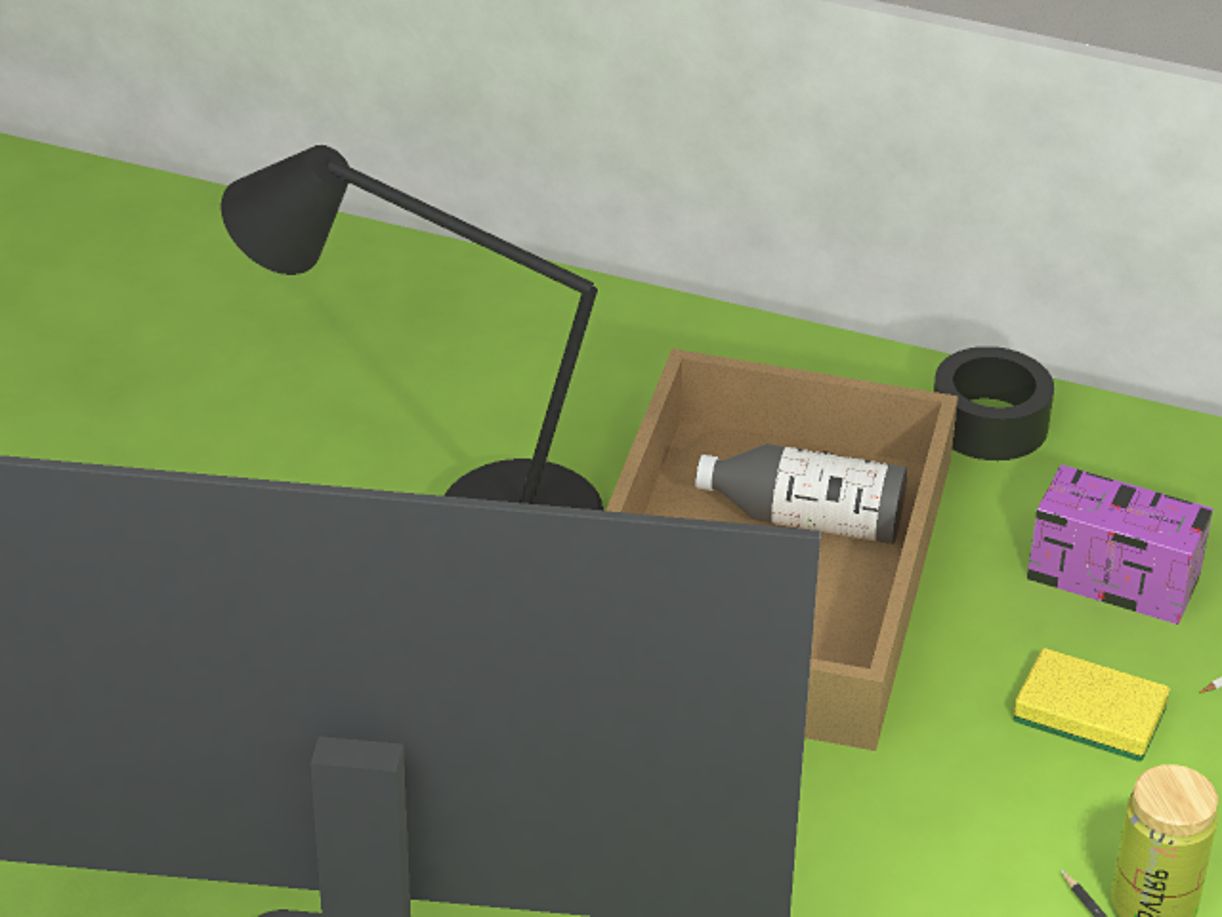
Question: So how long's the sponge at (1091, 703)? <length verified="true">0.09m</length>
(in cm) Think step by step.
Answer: Real span ≈ 9.0 cm (given)
Answer: 9.0 cm
